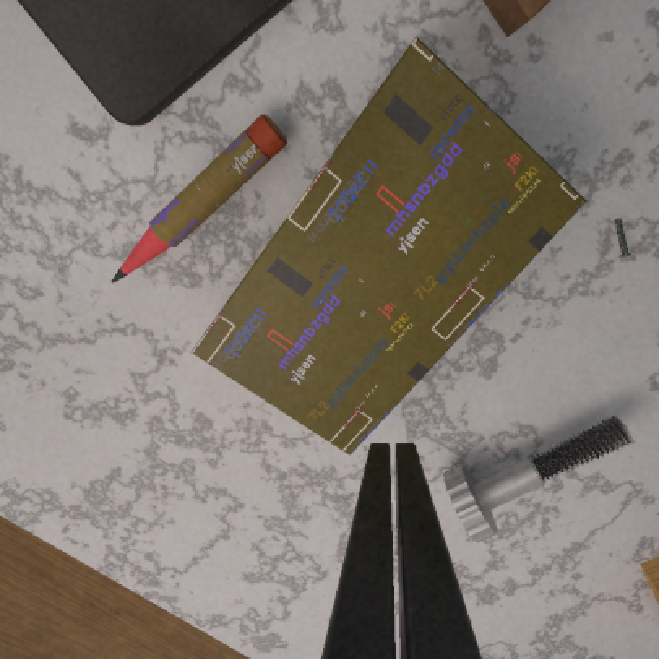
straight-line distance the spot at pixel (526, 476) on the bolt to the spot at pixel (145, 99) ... 24 centimeters.
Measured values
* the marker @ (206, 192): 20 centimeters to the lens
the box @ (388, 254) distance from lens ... 17 centimeters.
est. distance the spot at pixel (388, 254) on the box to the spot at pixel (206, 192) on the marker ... 8 centimeters.
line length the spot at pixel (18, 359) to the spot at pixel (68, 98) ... 13 centimeters.
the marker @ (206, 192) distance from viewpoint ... 20 centimeters.
